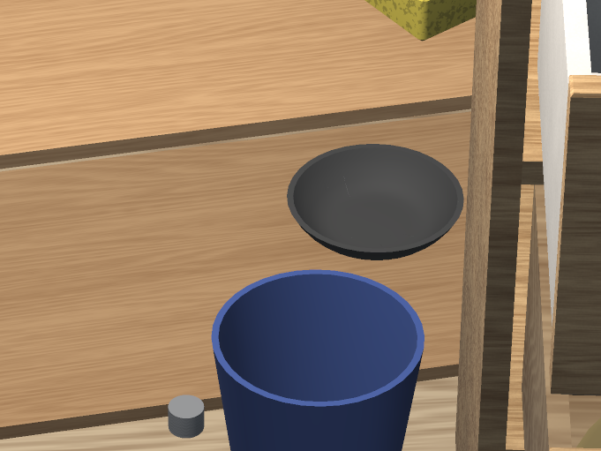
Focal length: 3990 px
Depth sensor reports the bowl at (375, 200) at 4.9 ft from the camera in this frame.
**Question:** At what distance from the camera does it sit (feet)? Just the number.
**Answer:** 4.9

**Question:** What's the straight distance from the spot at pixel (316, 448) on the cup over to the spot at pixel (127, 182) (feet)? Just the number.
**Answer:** 0.8

